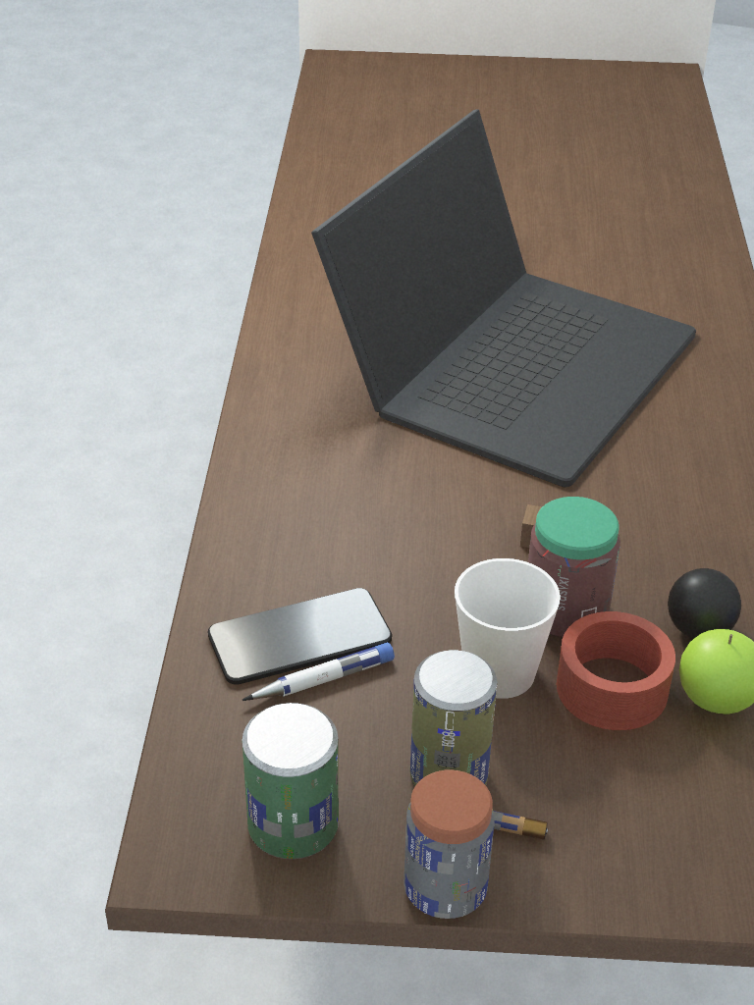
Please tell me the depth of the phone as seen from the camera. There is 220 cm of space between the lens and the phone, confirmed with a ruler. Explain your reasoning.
Depth = 220.0 cm (as stated)
Answer: 220.0 cm
